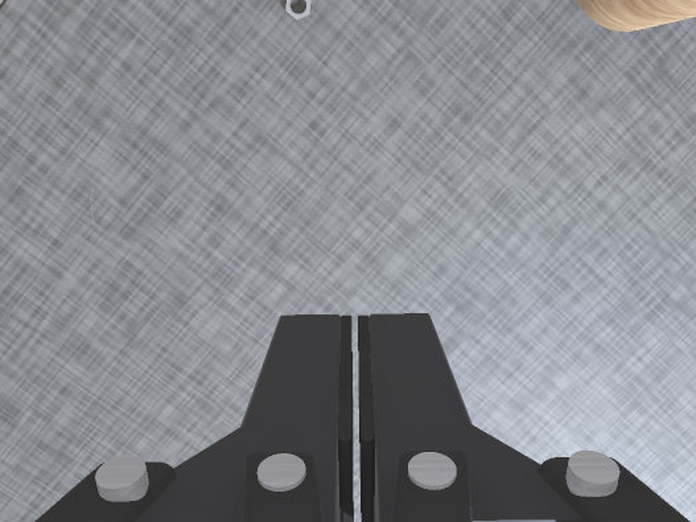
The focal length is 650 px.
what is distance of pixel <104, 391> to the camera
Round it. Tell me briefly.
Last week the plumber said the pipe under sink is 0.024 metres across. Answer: 0.3 metres or so.
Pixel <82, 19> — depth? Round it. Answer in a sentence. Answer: Pixel <82, 19> sits about 0.26 metres away.
